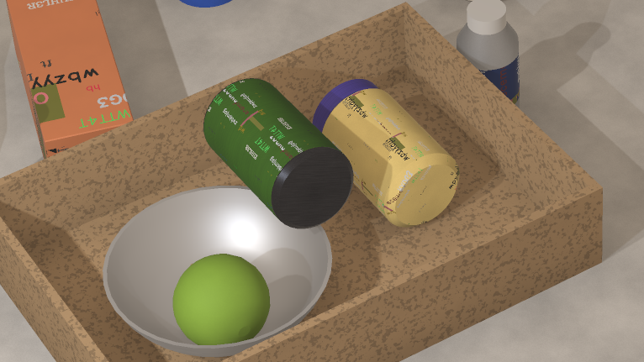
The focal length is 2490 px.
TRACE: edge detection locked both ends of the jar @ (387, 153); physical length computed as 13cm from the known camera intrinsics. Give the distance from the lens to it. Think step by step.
True span ≈ 13.0 cm (as stated)
Opposite edges: (326, 94), (442, 210)
Span in the image = √((442 - 326)² + (210 - 94)²) = 164 px
Distance from the camera = focal length × true span / span in the image = 2490 × 13.0 / 164 = 197.4 cm
